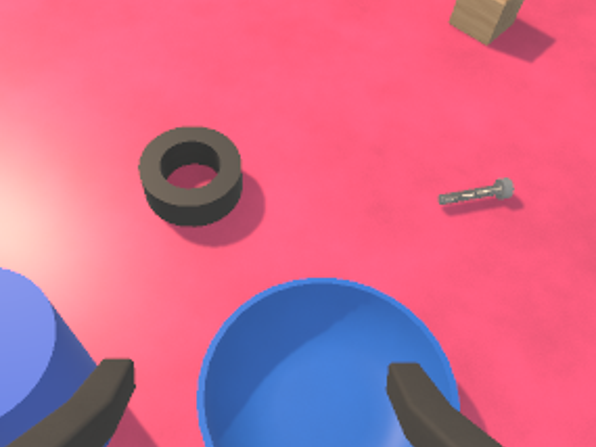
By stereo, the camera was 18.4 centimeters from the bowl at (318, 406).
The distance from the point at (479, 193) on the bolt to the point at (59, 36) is 21.5 centimeters.
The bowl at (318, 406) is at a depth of 18.4 centimeters.
